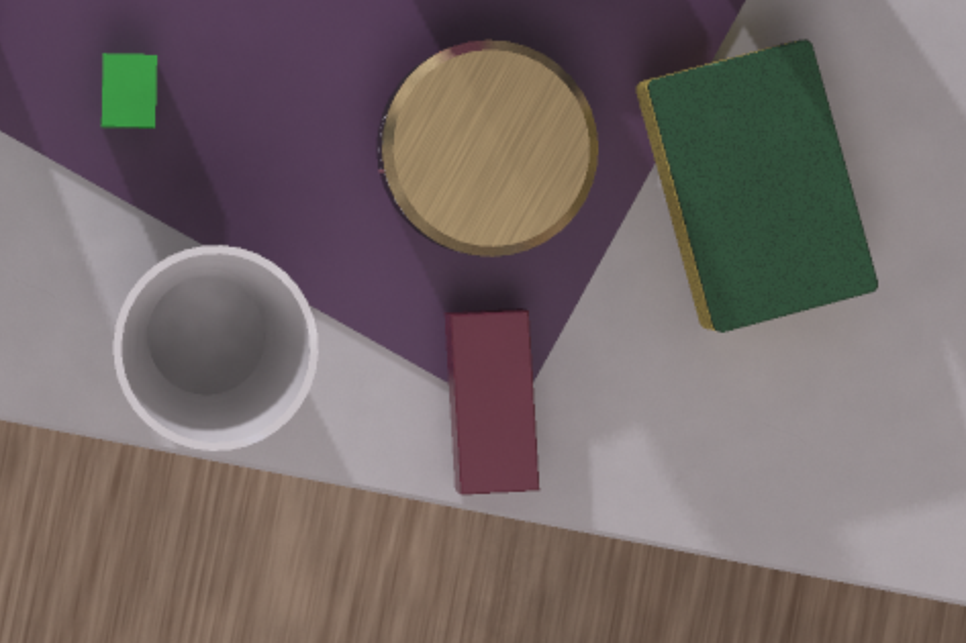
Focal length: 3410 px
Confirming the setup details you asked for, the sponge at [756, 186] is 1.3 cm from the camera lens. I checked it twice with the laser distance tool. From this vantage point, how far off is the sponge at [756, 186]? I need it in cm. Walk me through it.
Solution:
1.3 cm can't be right, so I'll go by the picture.
Physical size ≈ 10.3 cm
Edges: (722, 59), (791, 313)
Apparent size = √((791 - 722)² + (313 - 59)²) = 263 px
Distance = focal length × physical size / apparent size = 3410 × 10.3 / 263 = 133.5 cm
